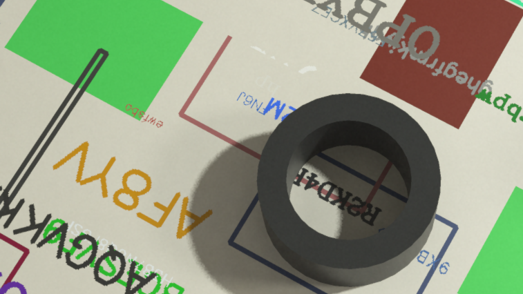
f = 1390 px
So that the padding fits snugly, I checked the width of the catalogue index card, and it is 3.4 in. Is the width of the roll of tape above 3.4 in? Yes
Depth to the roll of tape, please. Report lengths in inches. 34.4 in
